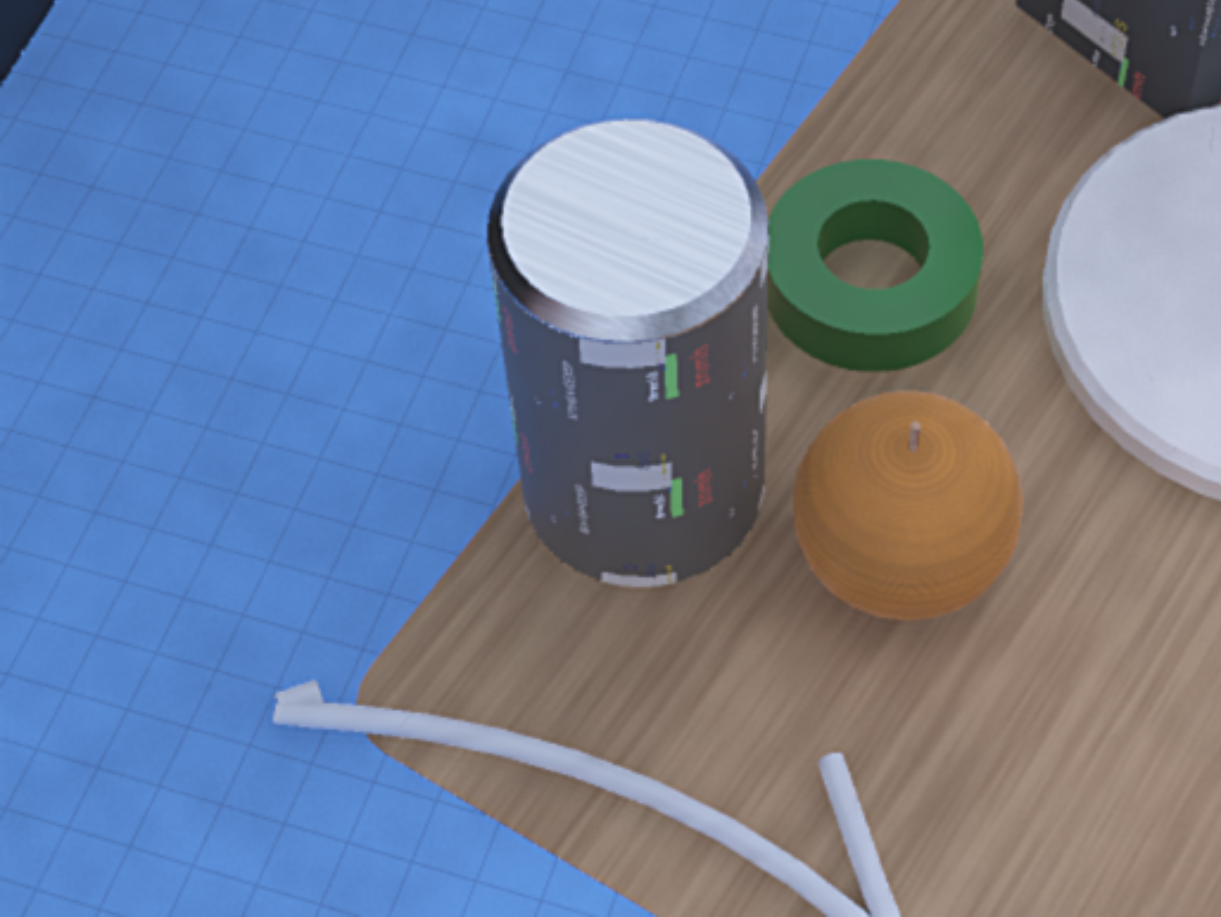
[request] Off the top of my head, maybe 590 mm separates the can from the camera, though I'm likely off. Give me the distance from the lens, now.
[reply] The depth is 552 mm.
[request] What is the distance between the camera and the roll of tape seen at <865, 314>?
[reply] Roughly 677 mm.
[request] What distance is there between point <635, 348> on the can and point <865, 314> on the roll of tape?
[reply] About 137 mm apart.
